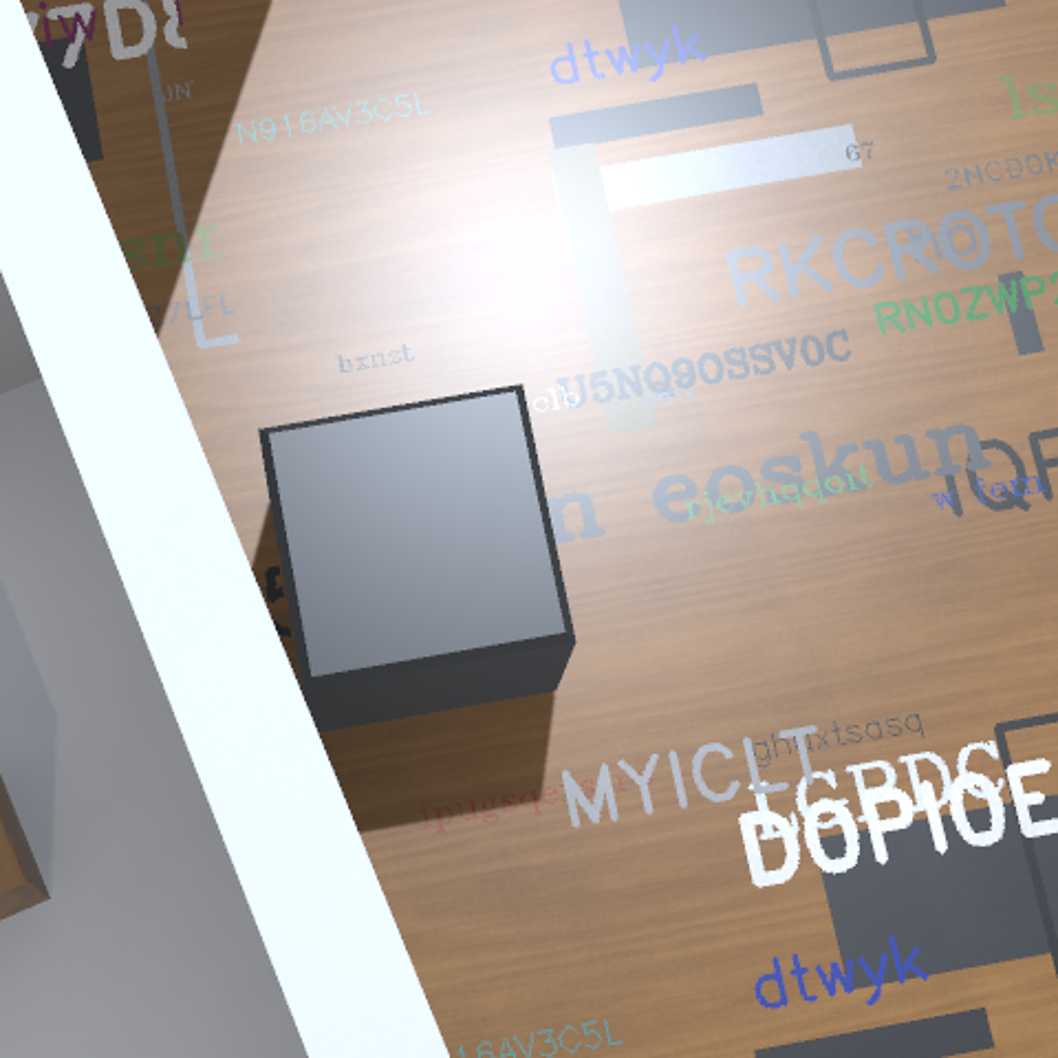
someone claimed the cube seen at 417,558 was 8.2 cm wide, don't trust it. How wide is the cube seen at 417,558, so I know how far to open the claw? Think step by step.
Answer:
Distance ≈ 34.8 cm
Opposite edges: (286, 581), (552, 534)
Apparent size = √((552 - 286)² + (581 - 534)²) = 270 px
Focal length ≈ 2290 px
True size = distance · apparent size / focal length = 34.8 · 270 / 2290 = 4.1 cm
